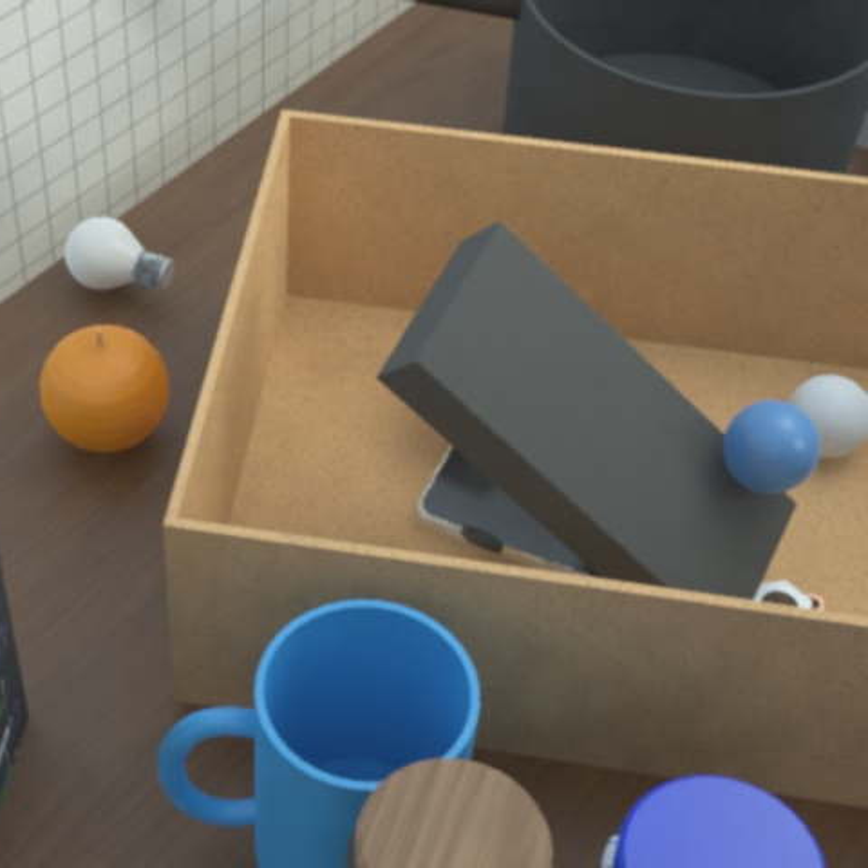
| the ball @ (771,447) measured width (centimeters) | 3.8 |
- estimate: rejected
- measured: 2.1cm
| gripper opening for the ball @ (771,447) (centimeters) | 2.1 |
